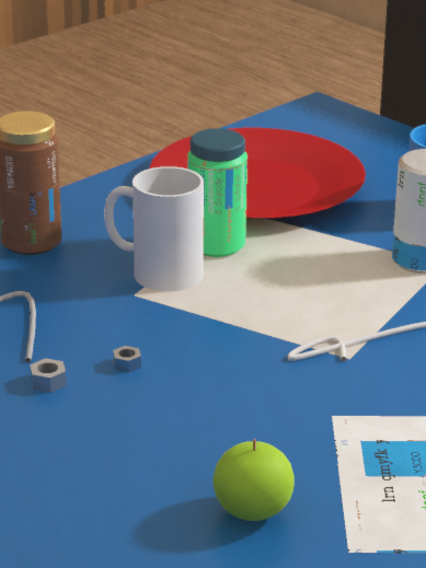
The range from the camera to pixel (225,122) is 4.4 metres.
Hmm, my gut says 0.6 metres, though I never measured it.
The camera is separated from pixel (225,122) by 4.4 metres.
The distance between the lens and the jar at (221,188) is 1.8 metres.
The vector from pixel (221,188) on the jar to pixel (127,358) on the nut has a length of 0.3 metres.
